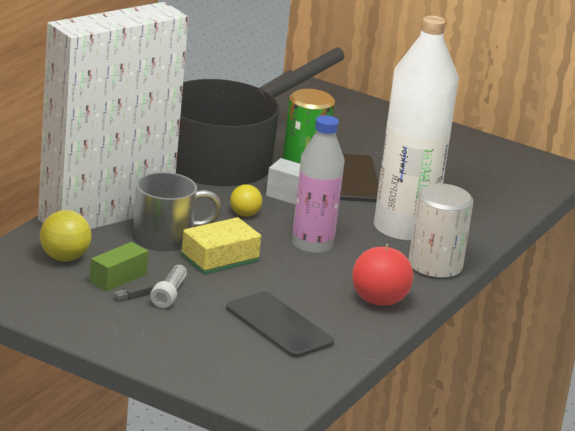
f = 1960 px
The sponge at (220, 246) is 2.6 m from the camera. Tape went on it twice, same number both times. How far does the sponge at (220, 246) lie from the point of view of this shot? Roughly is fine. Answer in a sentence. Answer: That's 2.6 m.
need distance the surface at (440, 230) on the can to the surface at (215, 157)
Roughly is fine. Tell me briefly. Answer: Straight line: 0.4 m.
